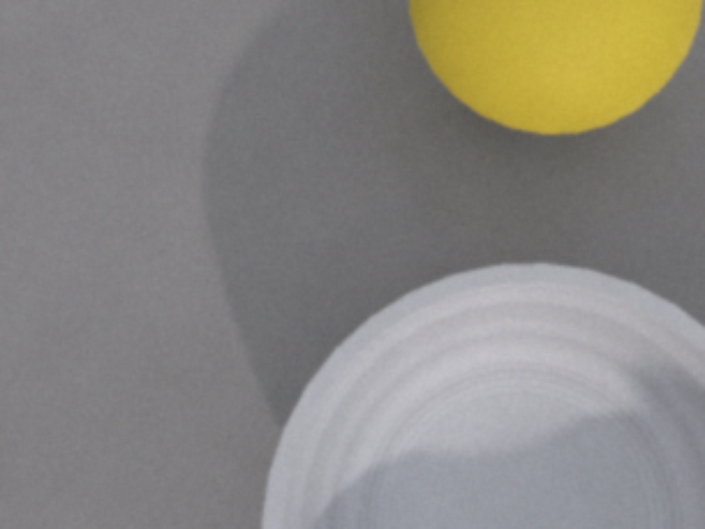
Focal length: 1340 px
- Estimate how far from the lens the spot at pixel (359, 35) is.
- 247mm.
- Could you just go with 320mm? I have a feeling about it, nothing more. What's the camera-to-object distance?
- 247mm.
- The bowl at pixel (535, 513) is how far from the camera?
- 234mm.
